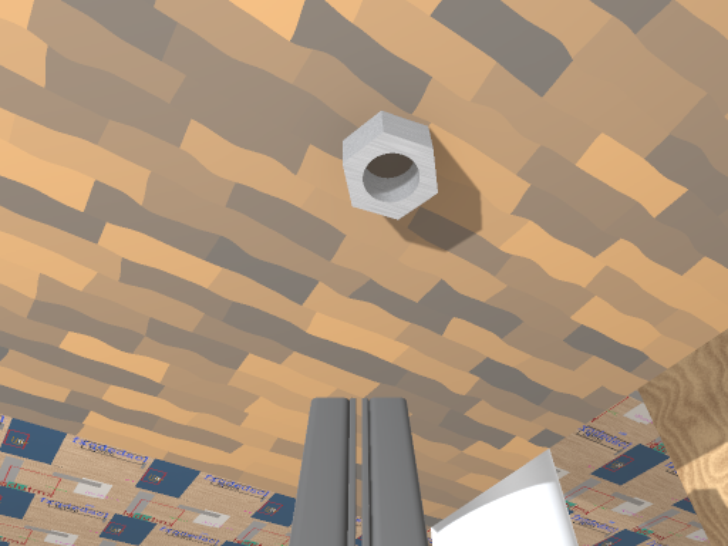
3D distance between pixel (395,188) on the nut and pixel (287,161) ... 3.4cm
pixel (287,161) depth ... 17.7cm
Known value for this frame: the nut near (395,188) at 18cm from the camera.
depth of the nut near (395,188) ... 18cm
